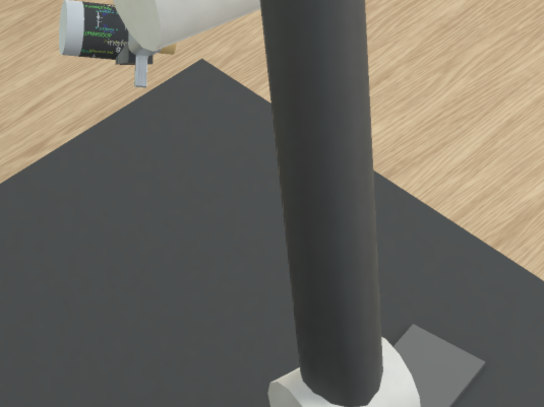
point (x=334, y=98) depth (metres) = 0.941
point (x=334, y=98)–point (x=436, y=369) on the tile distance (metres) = 0.486
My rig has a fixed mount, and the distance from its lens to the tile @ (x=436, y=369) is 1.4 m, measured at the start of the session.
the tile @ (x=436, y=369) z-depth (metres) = 1.4
